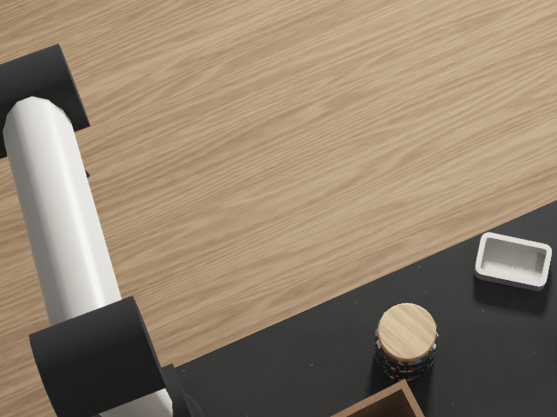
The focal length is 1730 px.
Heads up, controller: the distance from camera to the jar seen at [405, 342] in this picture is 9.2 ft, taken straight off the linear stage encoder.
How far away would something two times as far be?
18.4 ft
